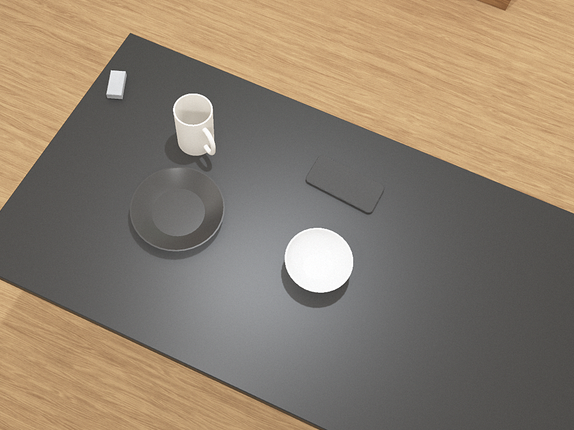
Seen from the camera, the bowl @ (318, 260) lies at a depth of 1.23m.
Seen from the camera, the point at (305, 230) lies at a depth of 1.21m.
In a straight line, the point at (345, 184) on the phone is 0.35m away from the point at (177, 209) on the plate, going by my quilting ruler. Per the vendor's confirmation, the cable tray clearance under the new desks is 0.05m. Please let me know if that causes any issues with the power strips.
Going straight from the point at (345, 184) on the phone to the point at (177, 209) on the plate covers 0.35m.
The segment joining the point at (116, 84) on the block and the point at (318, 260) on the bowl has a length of 0.59m.
